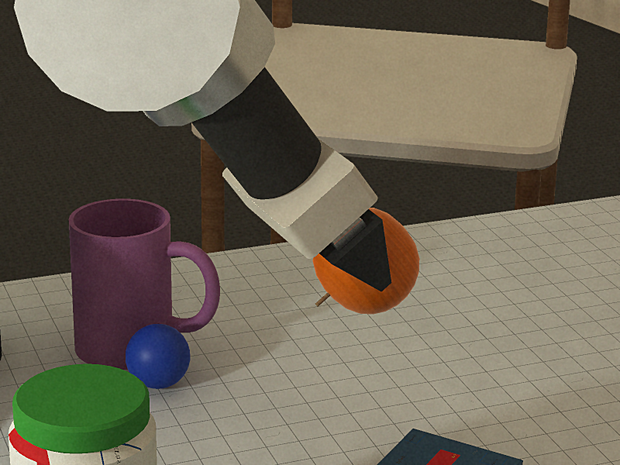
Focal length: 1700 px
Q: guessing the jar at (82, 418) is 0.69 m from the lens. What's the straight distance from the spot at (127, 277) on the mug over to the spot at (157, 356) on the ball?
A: About 0.059 m apart.
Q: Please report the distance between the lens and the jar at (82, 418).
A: That's 0.83 m.
